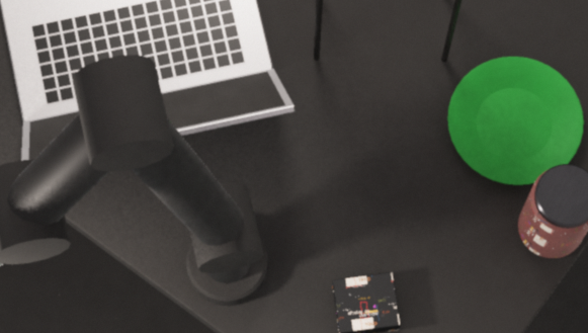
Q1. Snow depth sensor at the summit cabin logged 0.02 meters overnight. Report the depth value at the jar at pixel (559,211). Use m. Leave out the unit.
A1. 2.17

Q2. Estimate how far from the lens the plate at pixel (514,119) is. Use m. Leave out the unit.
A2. 2.36

